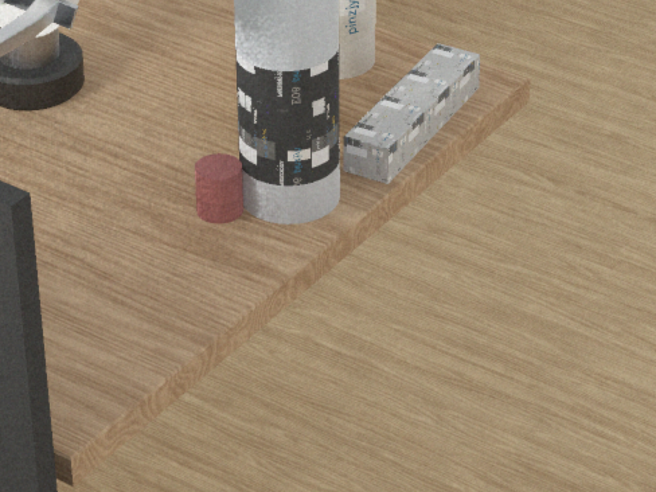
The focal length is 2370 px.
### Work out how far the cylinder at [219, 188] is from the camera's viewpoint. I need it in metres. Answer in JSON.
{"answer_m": 2.04}

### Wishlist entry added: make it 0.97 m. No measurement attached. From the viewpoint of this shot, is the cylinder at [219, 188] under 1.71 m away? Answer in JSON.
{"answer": false}

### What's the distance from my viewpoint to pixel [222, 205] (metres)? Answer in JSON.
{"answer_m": 2.05}

